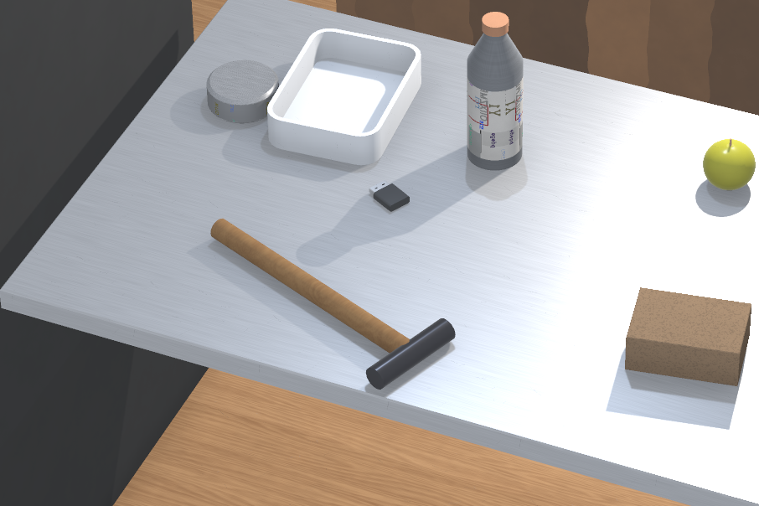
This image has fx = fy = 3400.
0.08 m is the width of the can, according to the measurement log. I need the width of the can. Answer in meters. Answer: Based on your figure, 0.08 m.
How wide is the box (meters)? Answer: 0.13 m wide.
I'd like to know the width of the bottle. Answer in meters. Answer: 0.06 m
